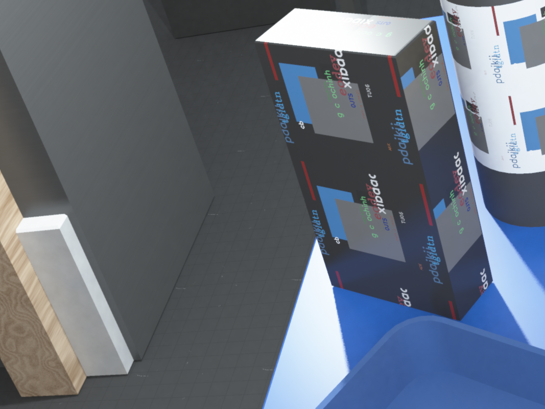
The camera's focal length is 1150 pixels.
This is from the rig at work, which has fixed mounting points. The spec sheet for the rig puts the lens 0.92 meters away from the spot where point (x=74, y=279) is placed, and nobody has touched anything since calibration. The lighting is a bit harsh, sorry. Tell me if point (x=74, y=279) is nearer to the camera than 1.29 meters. Yes
